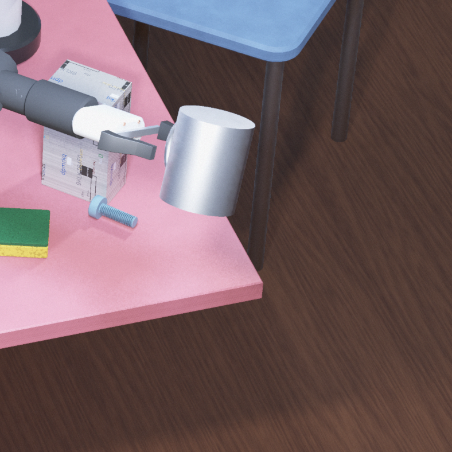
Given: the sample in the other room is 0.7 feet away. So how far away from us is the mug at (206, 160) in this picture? 11.4 feet
